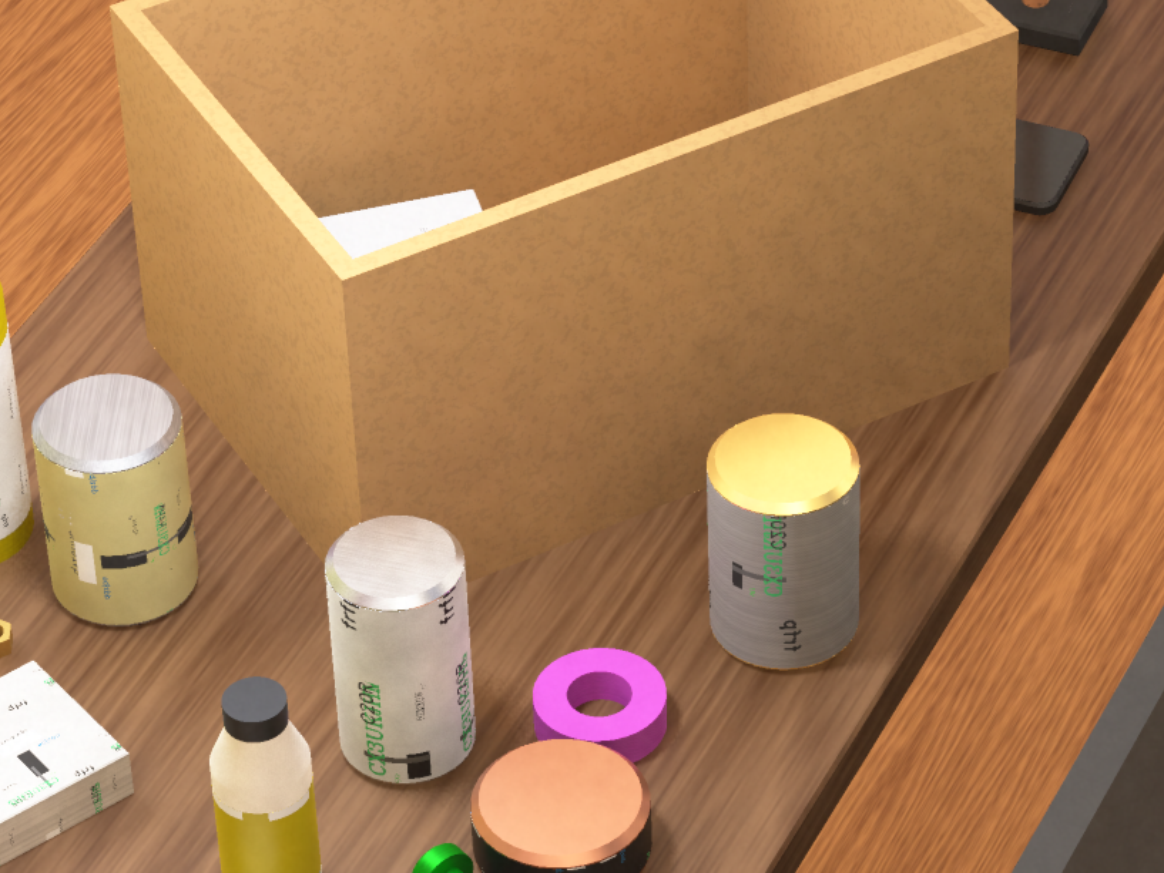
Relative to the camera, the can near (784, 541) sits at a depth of 8 feet.
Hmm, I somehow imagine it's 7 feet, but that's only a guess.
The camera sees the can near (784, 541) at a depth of 8 feet.
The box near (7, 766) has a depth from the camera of 8 feet.
